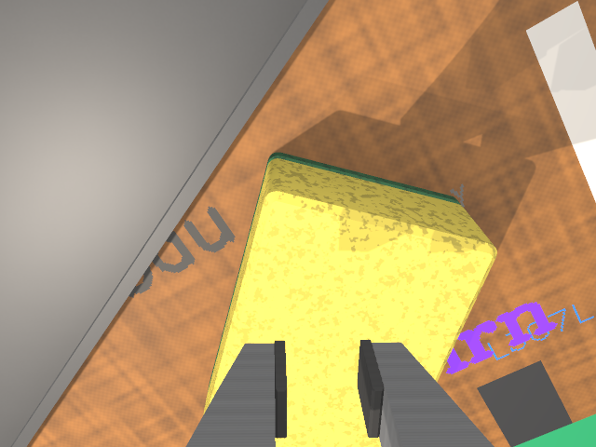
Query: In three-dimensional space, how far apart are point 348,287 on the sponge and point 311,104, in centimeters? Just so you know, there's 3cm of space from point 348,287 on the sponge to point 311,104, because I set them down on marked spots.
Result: The direct distance between point 348,287 on the sponge and point 311,104 works out to 3cm.
